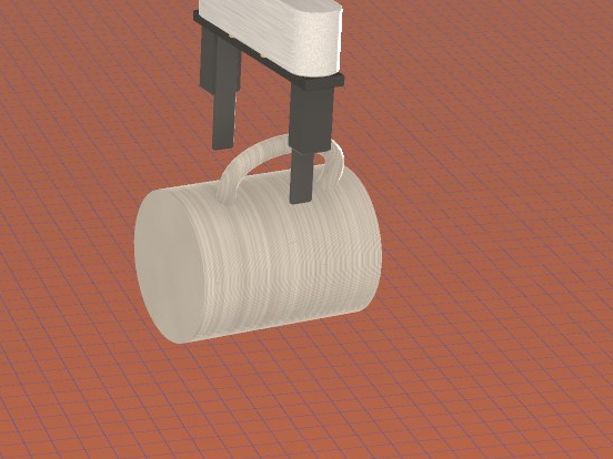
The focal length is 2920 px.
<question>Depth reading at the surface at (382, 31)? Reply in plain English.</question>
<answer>That's 17.4 feet.</answer>
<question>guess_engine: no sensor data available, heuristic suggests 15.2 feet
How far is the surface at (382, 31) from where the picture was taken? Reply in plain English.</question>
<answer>Close to 17.4 feet.</answer>
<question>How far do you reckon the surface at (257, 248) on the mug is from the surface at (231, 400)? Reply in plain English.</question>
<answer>That's roughly 7.6 feet.</answer>
